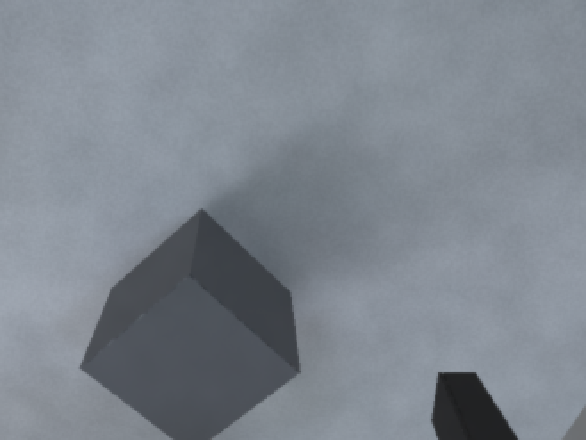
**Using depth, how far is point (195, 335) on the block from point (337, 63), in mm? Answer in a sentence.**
The distance from point (195, 335) on the block to point (337, 63) is 71 mm.

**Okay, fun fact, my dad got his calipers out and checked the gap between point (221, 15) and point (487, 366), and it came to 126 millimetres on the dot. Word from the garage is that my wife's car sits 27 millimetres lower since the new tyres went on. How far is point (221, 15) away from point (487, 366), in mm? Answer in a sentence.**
Between point (221, 15) and point (487, 366), the distance is 126 mm.

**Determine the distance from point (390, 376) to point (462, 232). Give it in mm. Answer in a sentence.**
The Euclidean distance from point (390, 376) to point (462, 232) measures 50 mm.

